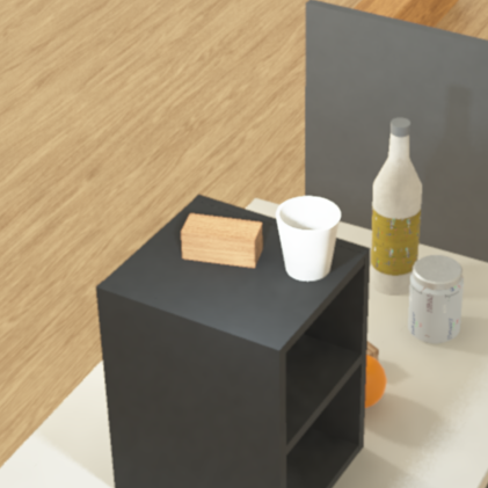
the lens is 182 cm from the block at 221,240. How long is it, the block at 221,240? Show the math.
Depth ≈ 182.0 cm, as given
Endpoints: (182, 235), (261, 245)
Size in the image = √((261 − 182)² + (245 − 235)²) = 80 px
Focal length ≈ 1560 px
Actual size = depth × size in the image / focal length = 182.0 × 80 / 1560 = 9.3 cm
